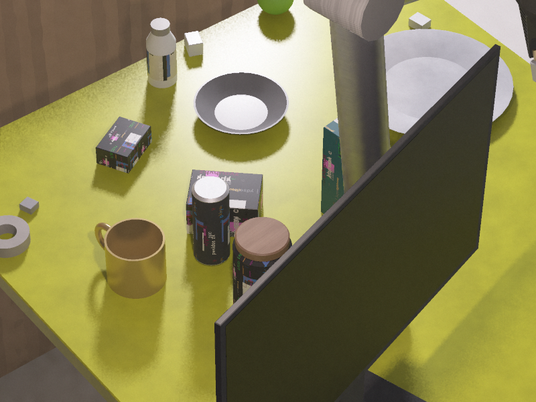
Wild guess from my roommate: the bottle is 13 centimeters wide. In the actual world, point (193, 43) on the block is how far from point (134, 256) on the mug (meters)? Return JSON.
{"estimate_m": 0.46}

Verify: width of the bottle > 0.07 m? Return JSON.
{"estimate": false}

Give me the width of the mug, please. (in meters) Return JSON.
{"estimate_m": 0.08}

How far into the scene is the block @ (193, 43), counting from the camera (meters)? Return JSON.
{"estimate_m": 3.18}

